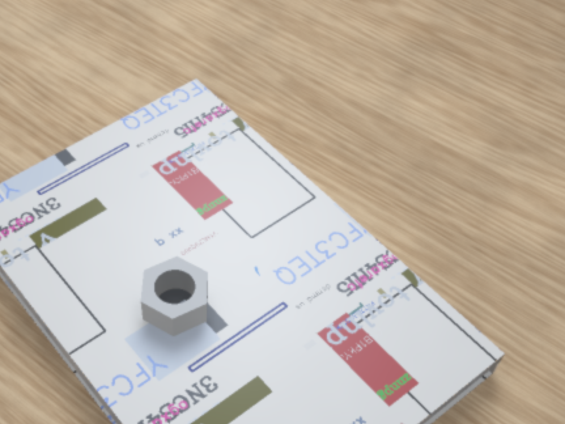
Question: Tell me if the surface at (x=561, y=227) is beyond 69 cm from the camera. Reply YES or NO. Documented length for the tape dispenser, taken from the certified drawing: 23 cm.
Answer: NO

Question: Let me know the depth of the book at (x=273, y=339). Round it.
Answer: I'd estimate 42 cm.

